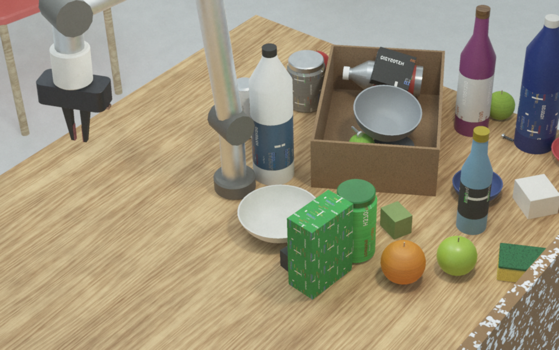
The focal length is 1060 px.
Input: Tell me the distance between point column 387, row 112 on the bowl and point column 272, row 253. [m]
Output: about 0.5 m
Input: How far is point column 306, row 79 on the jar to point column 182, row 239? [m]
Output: about 0.5 m
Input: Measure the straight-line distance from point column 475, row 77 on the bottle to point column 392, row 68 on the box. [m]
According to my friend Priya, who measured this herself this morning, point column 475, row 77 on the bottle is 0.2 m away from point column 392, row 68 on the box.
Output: 0.2 m
